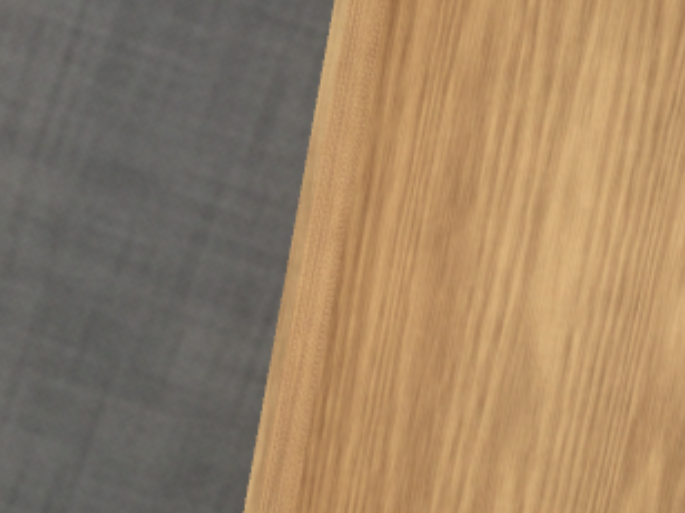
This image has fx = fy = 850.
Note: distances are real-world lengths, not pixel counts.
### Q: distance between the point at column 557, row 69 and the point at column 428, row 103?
around 0.044 m

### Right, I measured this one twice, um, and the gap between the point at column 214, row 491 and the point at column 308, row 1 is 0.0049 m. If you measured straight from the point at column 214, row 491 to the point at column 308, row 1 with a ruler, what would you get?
It looks closer to 0.168 m, so I'd double-check that 0.0049 m.

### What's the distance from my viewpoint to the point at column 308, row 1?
around 0.28 m

